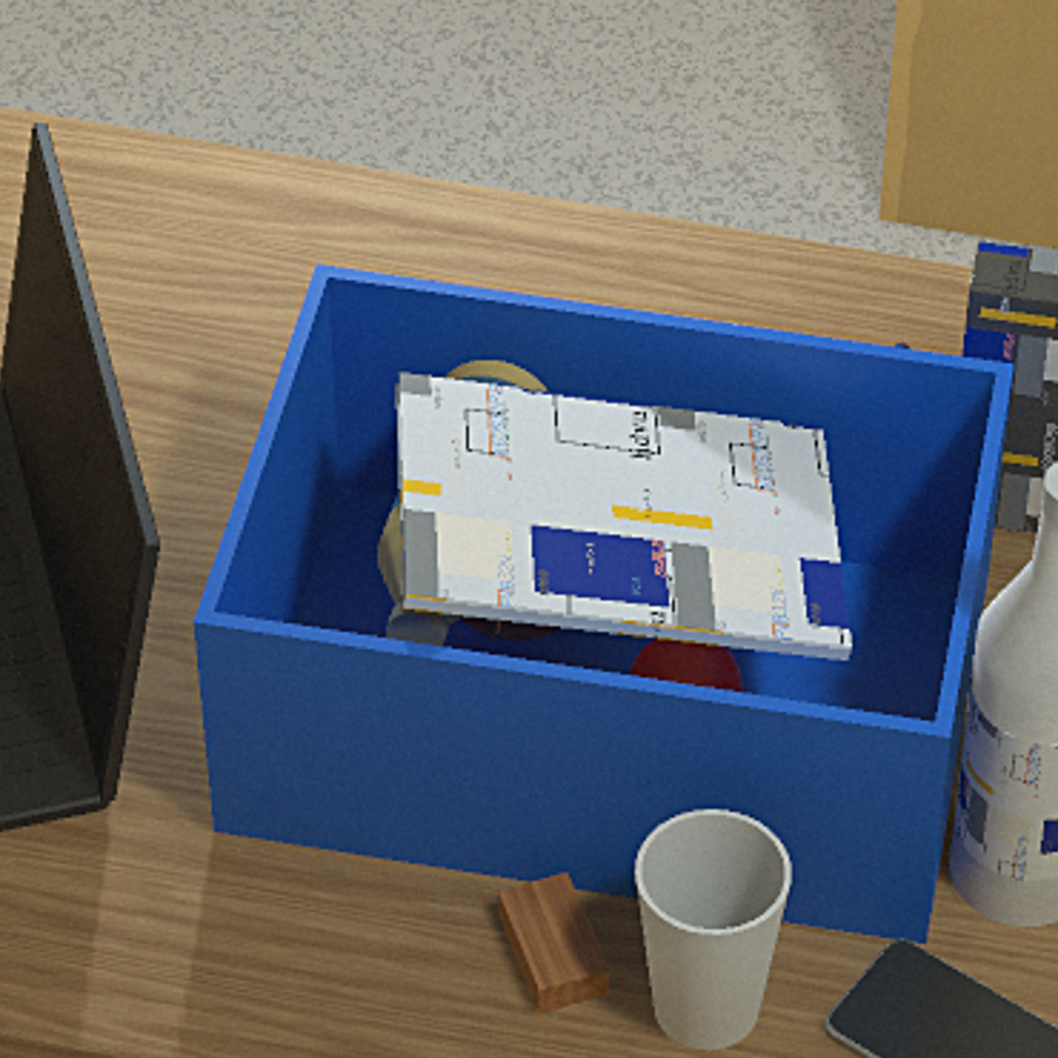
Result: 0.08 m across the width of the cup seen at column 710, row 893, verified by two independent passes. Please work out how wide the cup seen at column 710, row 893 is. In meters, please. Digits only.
0.08
